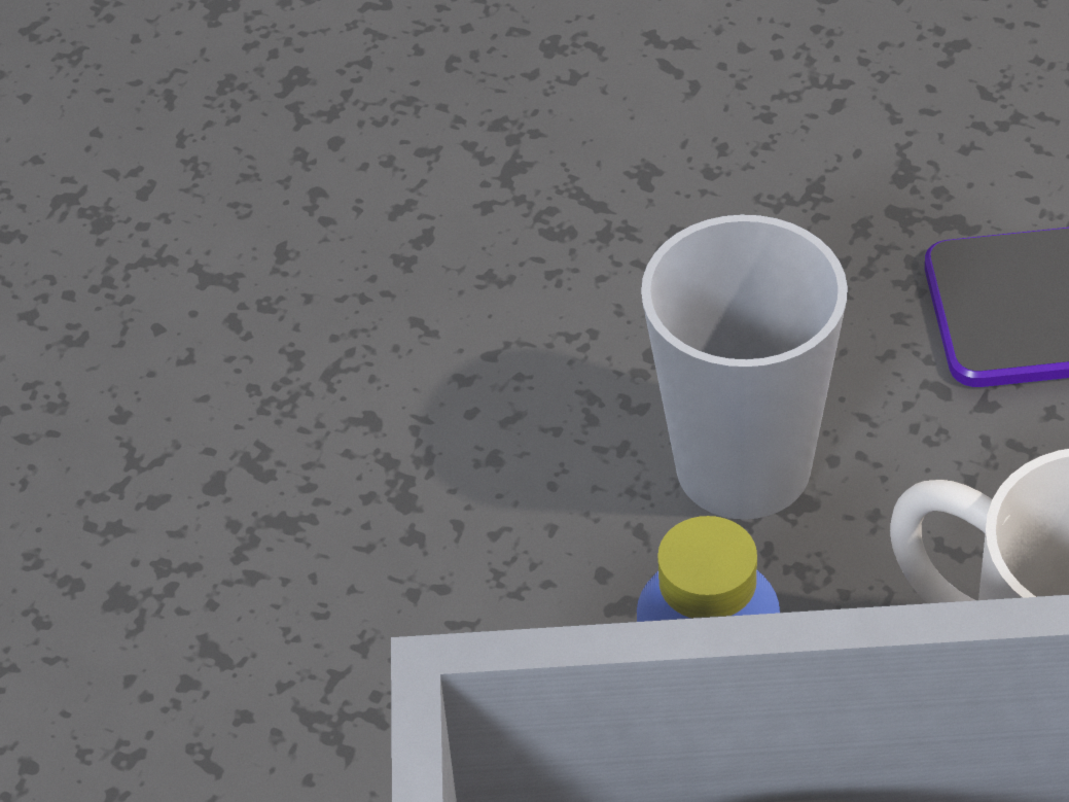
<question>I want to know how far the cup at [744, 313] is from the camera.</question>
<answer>102.4 cm</answer>
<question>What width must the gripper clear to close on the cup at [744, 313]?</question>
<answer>6.1 cm</answer>
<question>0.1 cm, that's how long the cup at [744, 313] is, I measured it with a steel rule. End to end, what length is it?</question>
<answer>Roughly 10.5 cm. The 0.1 cm figure must have the wrong number or unit.</answer>
